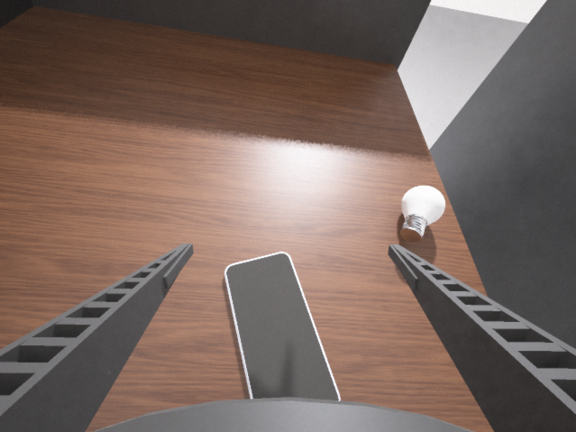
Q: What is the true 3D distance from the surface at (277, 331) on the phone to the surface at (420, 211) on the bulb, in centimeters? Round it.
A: 22 centimeters
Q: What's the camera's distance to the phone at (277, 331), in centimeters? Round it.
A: 25 centimeters
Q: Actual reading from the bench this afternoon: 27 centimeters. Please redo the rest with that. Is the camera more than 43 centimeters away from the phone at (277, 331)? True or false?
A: false
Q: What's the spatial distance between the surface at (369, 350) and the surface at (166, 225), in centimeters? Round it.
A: 29 centimeters
